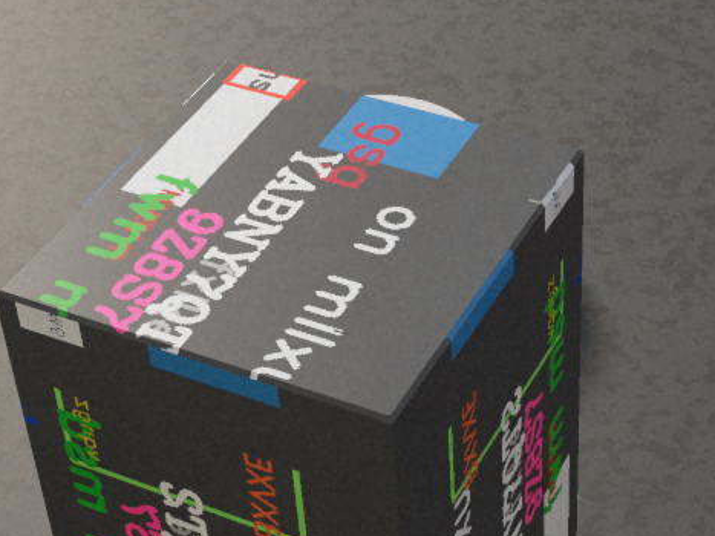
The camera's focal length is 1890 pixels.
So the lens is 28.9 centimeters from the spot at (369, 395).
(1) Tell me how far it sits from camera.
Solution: 28.9 centimeters
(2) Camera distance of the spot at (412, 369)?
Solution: 29.3 centimeters
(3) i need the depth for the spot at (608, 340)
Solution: 59.7 centimeters
